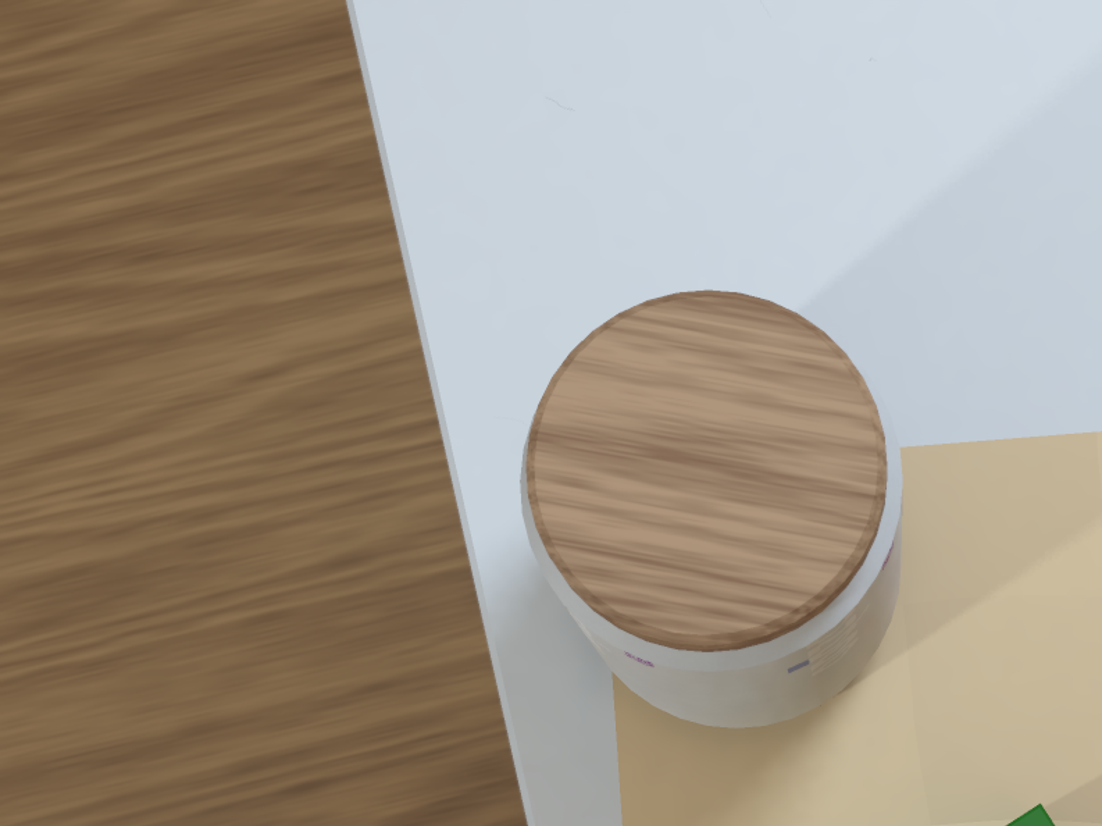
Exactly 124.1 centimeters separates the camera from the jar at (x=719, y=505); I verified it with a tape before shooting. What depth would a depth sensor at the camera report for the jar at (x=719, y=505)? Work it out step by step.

Depth = 124.1 cm (given)
No estimate is needed, so the answer is 124.1 cm.
